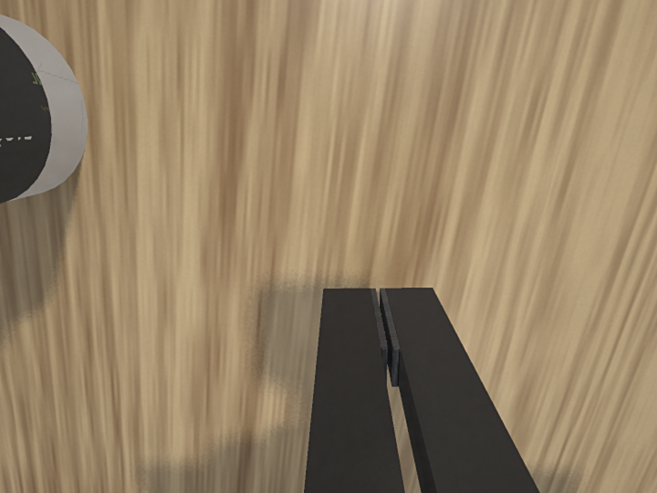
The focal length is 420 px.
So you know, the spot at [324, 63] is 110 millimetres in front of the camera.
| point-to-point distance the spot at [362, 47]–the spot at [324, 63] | 11 millimetres |
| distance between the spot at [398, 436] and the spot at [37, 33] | 164 millimetres |
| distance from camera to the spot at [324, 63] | 110 millimetres |
